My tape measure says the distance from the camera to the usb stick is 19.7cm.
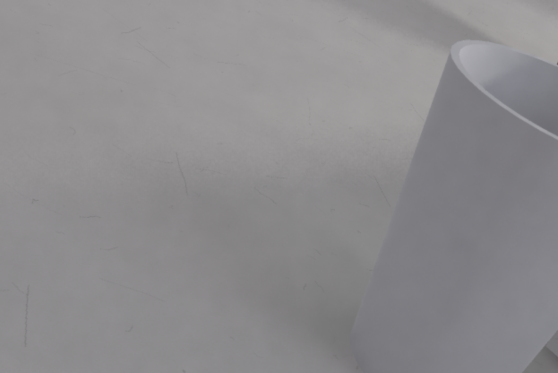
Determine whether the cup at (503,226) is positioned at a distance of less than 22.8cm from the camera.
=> no
